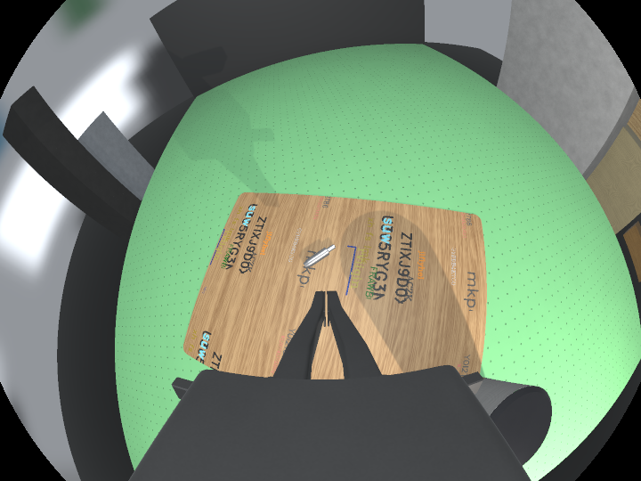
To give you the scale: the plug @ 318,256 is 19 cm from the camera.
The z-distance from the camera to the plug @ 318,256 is 19 cm.
